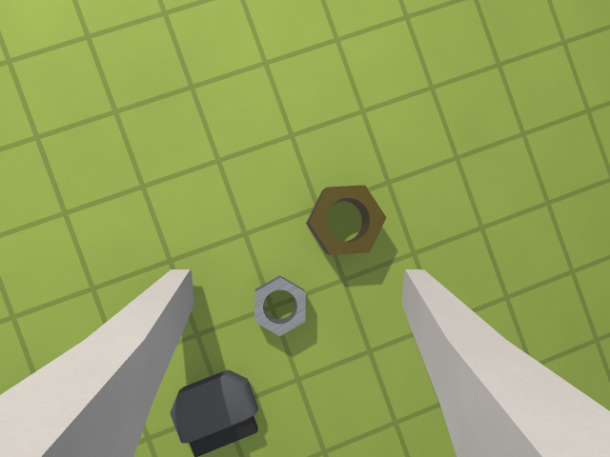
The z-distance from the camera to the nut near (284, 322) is 171 mm.
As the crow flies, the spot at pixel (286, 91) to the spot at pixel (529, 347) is 147 mm.
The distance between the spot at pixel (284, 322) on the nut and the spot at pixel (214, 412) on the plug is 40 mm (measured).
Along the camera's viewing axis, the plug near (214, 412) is 159 mm out.
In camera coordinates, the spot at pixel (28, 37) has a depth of 166 mm.
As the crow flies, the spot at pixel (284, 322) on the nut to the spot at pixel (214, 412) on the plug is 40 mm.
